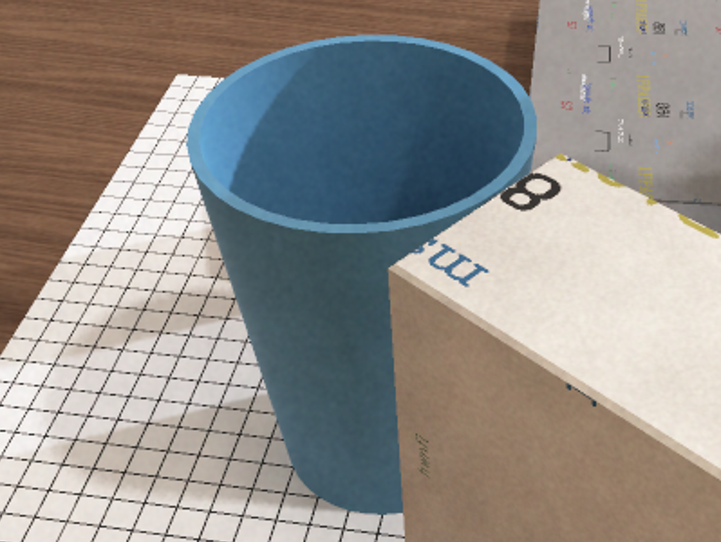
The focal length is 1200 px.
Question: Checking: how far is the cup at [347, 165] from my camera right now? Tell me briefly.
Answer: The depth of the cup at [347, 165] is 0.327 meters.

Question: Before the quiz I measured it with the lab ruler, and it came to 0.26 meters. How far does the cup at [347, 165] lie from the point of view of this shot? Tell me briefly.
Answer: The range from the camera to the cup at [347, 165] is 0.26 meters.

